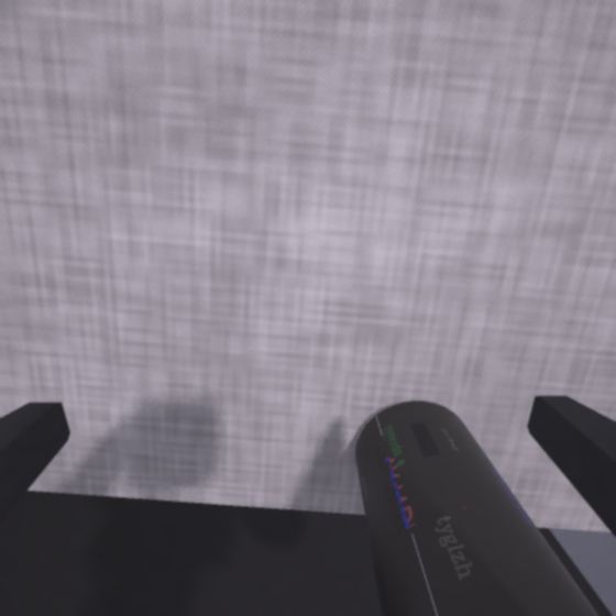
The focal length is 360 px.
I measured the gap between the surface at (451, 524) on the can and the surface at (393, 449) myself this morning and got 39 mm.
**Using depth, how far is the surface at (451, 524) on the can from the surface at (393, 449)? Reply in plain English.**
The direct distance between the surface at (451, 524) on the can and the surface at (393, 449) works out to 39 mm.

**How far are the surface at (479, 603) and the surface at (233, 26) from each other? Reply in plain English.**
Taking depth into account, the surface at (479, 603) and the surface at (233, 26) are 186 mm apart.

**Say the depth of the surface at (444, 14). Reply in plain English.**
The surface at (444, 14) sits 127 mm from the camera.

